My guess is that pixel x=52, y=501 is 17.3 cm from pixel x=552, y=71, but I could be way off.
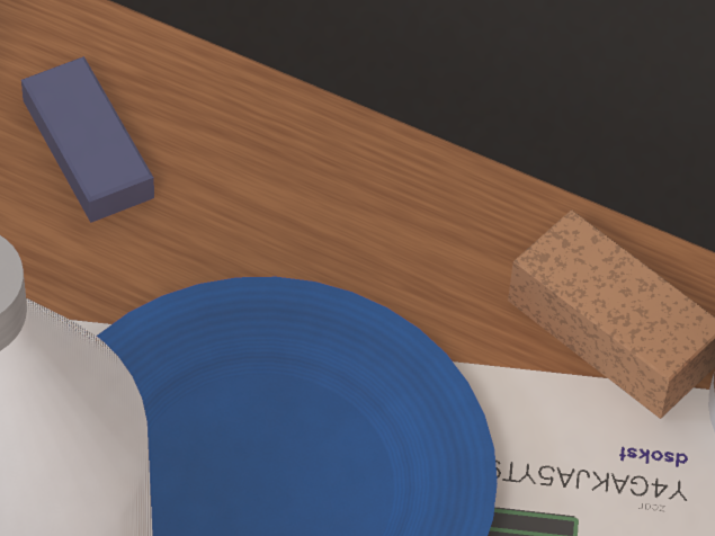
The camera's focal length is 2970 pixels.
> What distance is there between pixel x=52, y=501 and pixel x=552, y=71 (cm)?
85.5
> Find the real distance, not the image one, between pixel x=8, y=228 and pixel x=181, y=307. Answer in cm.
8.2
